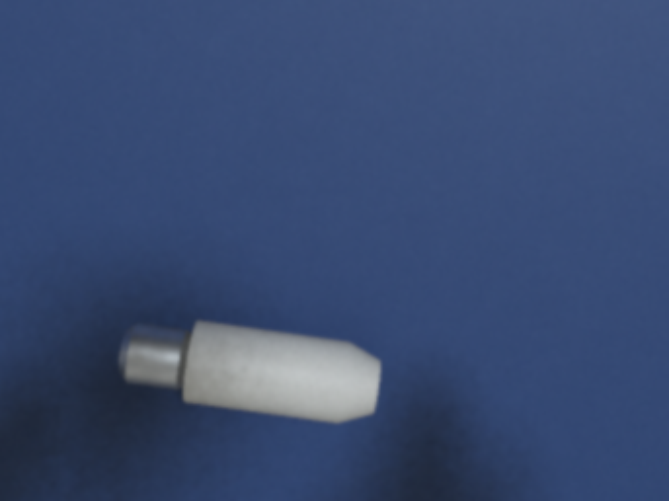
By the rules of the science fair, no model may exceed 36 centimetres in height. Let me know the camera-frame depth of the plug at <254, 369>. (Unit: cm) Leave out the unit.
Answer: 23.2
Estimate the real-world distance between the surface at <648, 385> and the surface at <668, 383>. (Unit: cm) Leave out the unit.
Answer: 0.4
